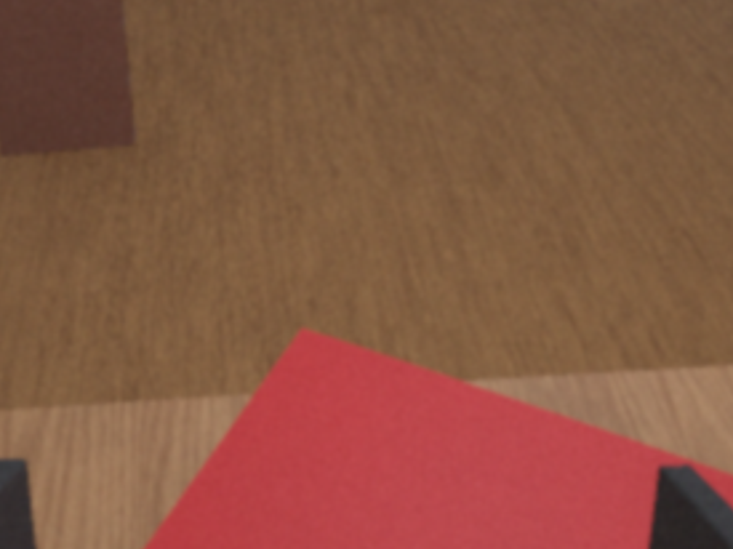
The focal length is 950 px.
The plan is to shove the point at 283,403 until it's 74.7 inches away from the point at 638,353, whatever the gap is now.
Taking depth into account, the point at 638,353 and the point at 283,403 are 58.5 inches apart.
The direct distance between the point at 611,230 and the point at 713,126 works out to 27.8 inches.
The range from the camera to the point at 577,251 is 80.1 inches.
